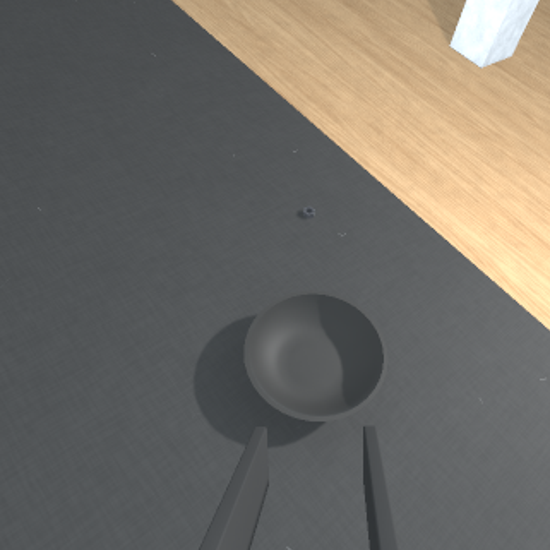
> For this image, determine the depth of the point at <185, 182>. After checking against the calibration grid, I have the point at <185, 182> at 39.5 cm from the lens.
39.5 cm
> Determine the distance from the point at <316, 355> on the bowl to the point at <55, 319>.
18.1 cm
